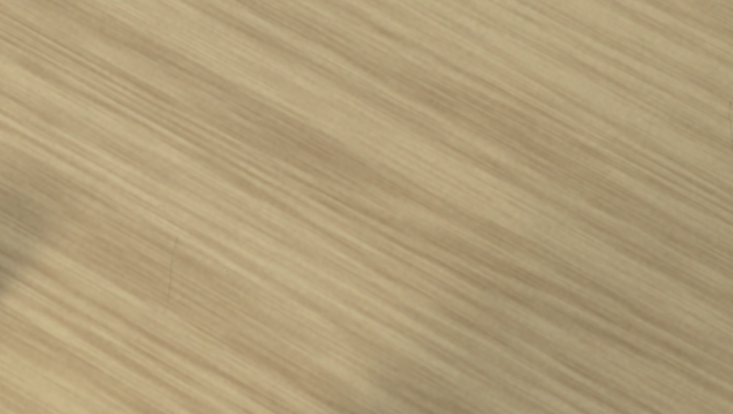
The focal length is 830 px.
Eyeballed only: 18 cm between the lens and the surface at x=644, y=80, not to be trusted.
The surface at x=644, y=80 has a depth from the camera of 41.8 cm.
